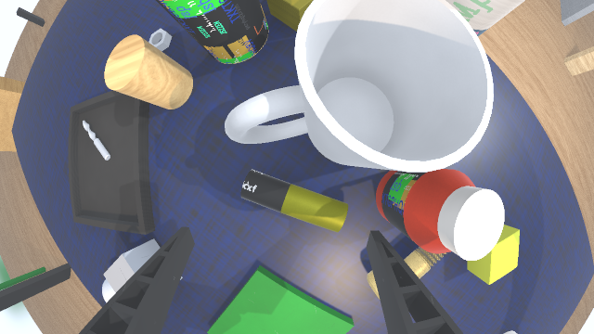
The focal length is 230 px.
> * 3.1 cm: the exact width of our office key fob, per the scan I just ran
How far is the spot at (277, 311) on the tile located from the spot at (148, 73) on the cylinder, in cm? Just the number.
19.4
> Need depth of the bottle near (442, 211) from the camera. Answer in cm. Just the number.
8.1
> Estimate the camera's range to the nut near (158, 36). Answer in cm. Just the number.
16.4
